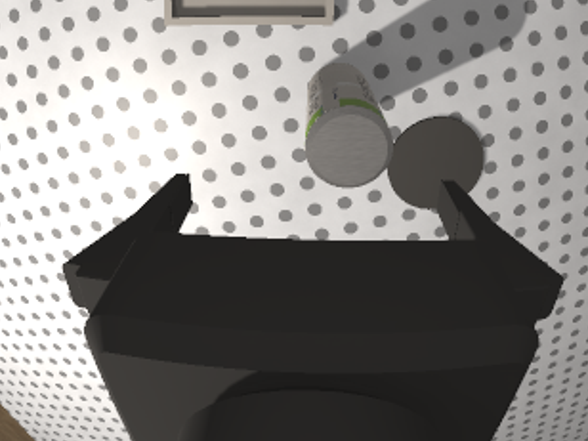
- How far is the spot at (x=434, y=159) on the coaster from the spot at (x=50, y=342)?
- 0.563m
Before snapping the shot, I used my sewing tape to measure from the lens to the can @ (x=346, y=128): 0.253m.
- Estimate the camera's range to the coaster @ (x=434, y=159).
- 0.4m
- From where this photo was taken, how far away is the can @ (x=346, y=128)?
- 0.253m
